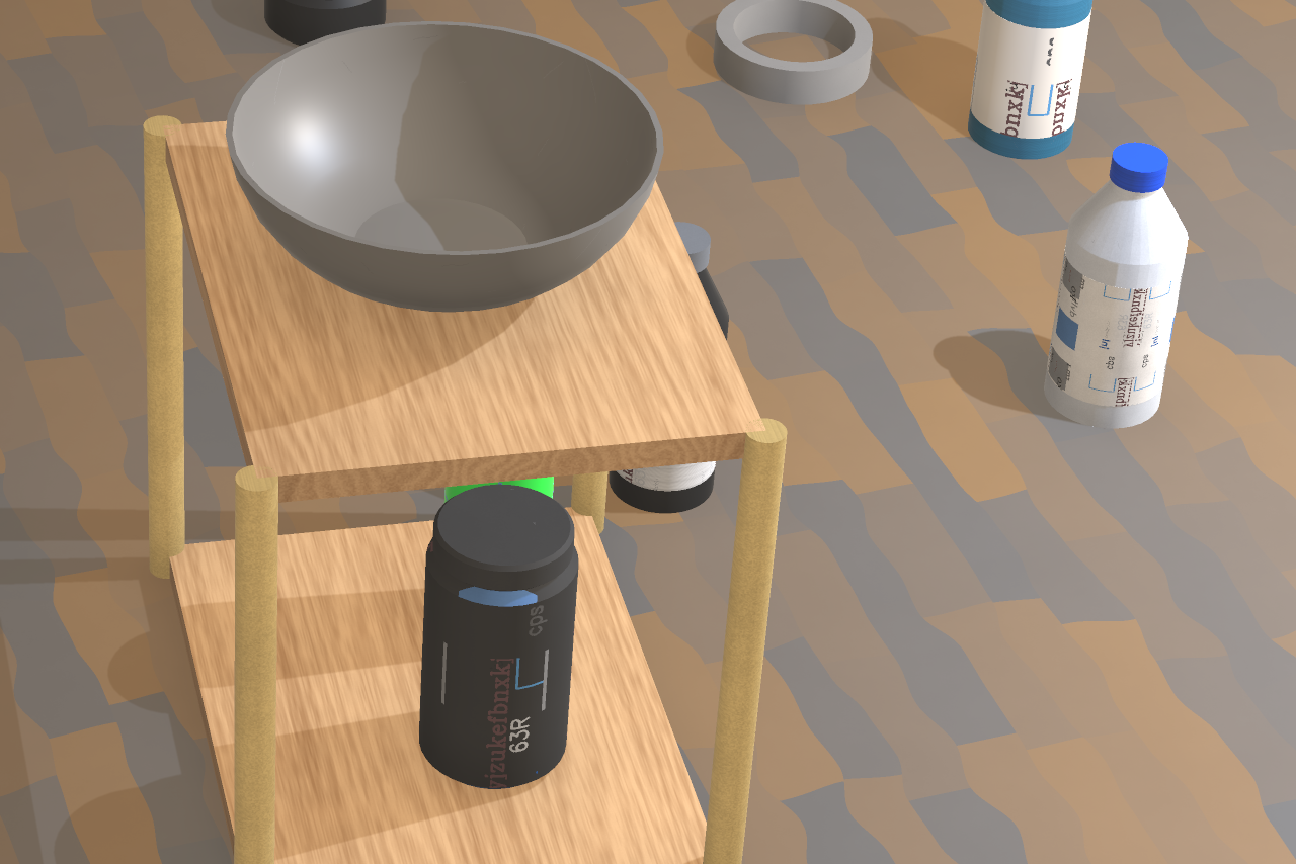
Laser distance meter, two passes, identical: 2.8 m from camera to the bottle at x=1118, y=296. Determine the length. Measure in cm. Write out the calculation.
Distance from the camera = 280.0 cm (your figure)
Opposite edges: (1097, 426), (1142, 143)
Size in pixels = sqrt((1142 - 1097)^2 + (426 - 143)^2) = 287 px
Focal length ≈ 3940 px
Physical size = distance from the camera * size in pixels / focal length = 280.0 * 287 / 3940 = 20.4 cm
